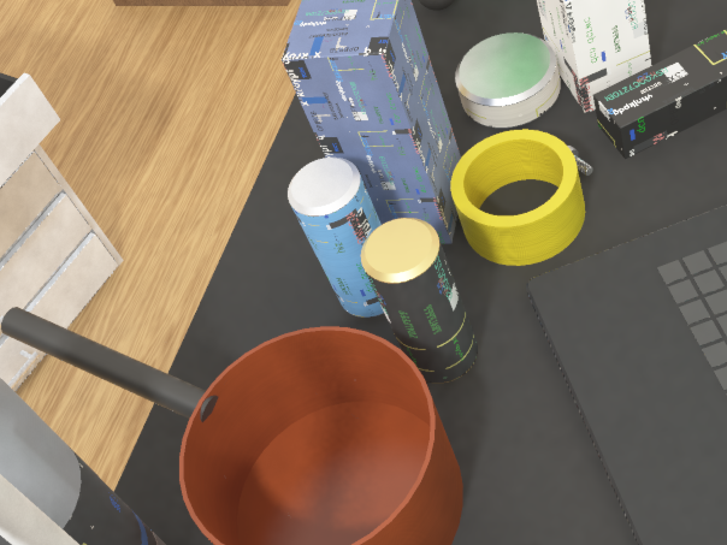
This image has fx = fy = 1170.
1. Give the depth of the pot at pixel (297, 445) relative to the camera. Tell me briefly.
Depth: 84.6 cm.
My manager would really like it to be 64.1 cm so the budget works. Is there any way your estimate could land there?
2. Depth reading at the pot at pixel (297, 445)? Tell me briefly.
The depth is 84.6 cm.
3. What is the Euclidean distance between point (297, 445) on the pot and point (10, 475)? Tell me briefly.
Around 26.1 cm.
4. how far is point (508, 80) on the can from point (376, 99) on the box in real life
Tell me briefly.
roughly 19.9 cm
